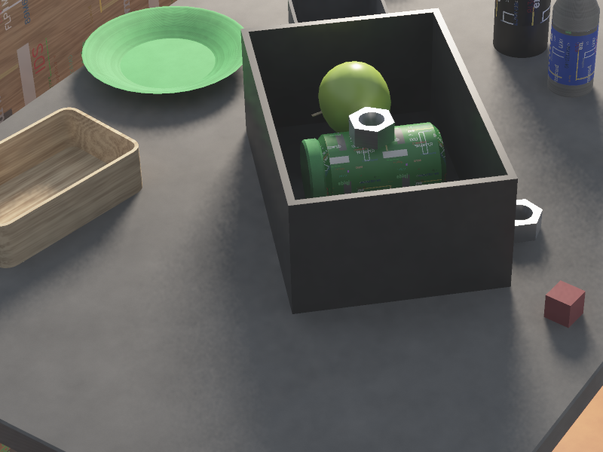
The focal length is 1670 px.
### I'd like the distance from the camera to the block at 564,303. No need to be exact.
The camera is 145 centimetres from the block at 564,303.

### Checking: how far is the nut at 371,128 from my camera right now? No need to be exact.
About 154 centimetres.

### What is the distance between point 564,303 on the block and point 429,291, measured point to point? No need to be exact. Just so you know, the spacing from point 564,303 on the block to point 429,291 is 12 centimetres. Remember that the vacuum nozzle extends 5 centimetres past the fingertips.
The answer is 12 centimetres.

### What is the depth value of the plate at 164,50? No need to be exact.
The depth is 180 centimetres.

